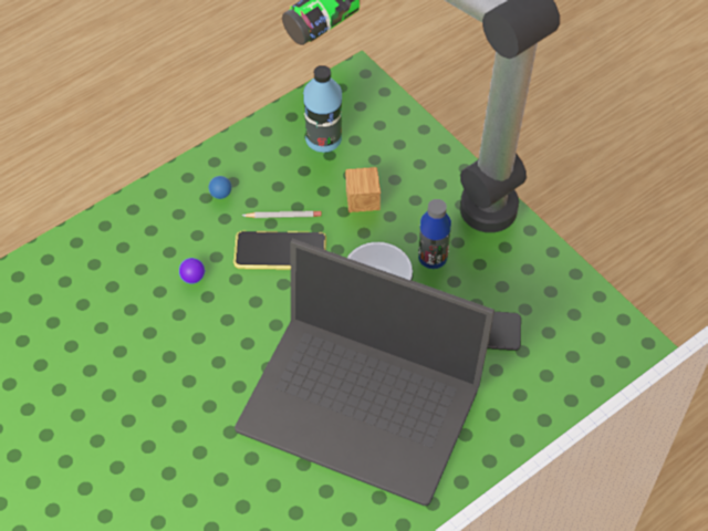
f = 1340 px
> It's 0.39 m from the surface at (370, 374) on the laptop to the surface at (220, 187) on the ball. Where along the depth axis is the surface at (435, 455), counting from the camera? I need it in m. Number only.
1.83
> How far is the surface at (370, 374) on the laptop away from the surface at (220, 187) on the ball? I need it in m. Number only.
0.39
